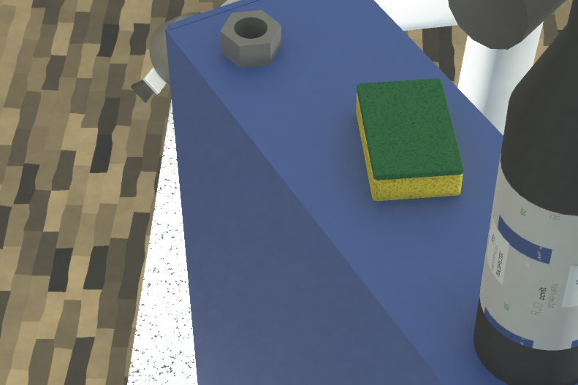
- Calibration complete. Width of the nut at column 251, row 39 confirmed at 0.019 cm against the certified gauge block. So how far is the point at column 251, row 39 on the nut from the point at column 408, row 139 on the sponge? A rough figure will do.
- approx 15 cm
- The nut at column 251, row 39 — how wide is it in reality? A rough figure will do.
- 0.019 cm can't be right. It looks like about 4 cm.
